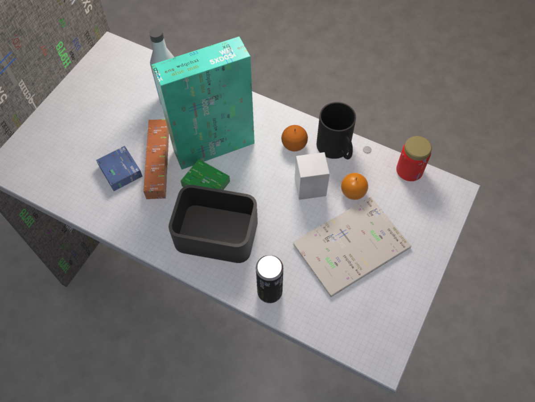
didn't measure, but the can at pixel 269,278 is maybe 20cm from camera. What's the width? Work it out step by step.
Distance from the camera ≈ 111.8 cm
Edges: (256, 279), (282, 279)
Size in the image = 282 - 256 = 26 px
Focal length ≈ 580 px
Actual size = distance from the camera · size in the image / focal length = 111.8 · 26 / 580 = 5.0 cm
